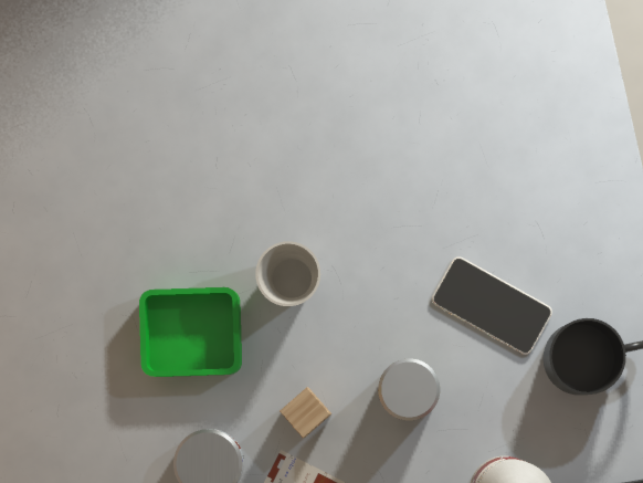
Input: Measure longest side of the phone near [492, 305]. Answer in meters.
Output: approximately 0.14 meters
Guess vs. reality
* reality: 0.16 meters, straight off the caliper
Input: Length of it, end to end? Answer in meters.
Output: 0.16 meters
